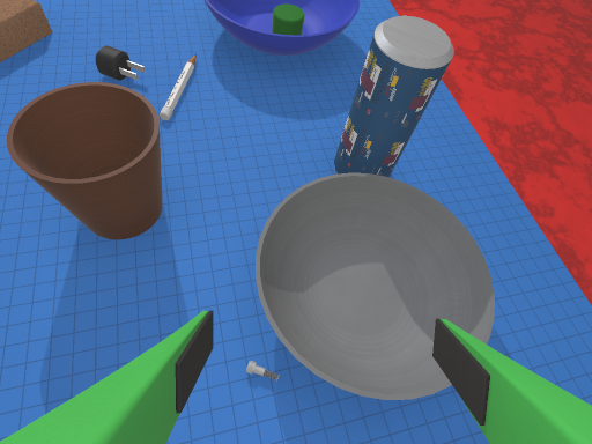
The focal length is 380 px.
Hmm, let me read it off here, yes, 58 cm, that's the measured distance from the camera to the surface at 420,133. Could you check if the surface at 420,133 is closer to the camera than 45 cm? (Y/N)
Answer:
N
